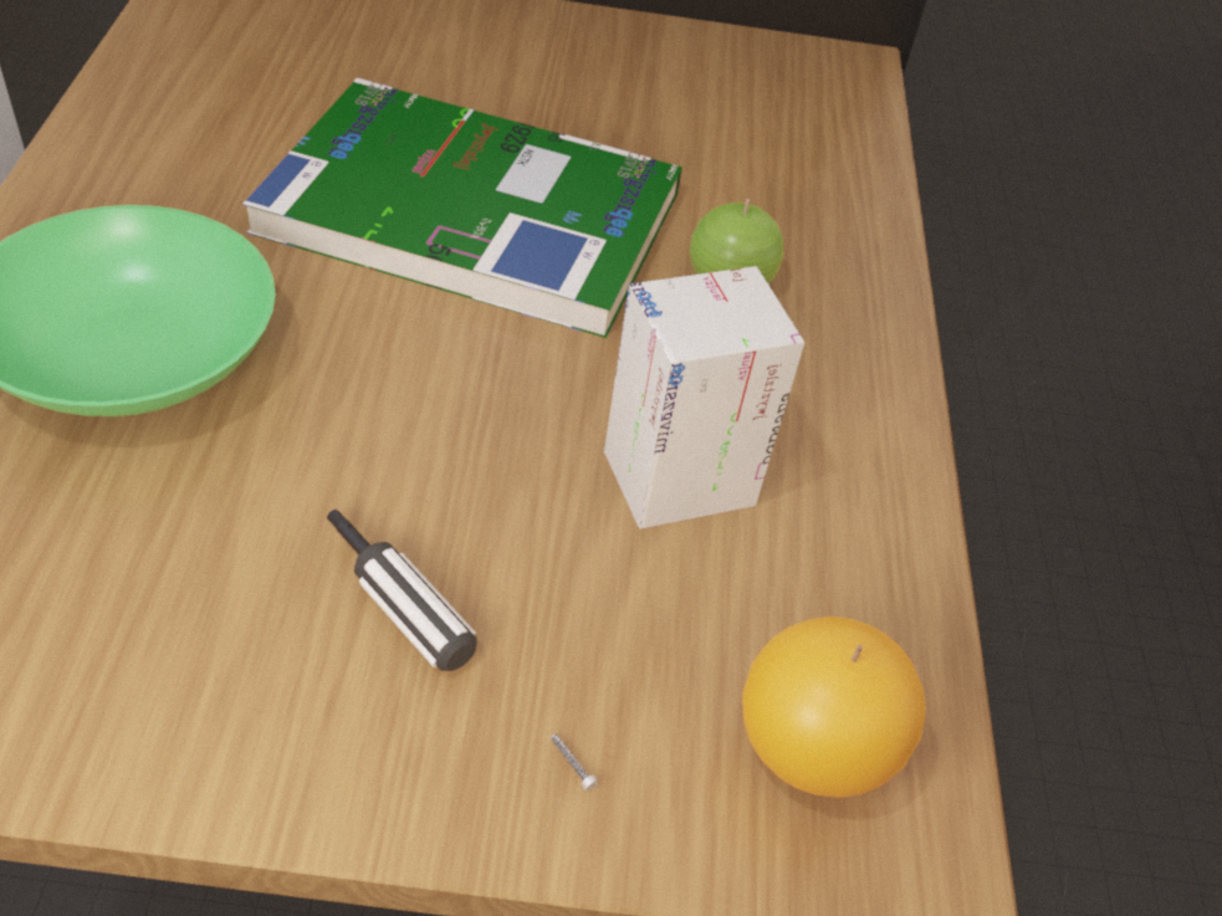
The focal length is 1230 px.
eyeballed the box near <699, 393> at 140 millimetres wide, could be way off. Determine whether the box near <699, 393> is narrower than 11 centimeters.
yes
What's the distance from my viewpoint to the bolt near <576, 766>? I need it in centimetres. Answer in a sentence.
It's roughly 57.2 centimeters from the lens.
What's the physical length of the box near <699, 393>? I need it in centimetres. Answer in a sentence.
I make the box near <699, 393> about 13.6 centimeters.
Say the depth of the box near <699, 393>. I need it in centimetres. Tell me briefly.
Approximately 60.4 centimeters.
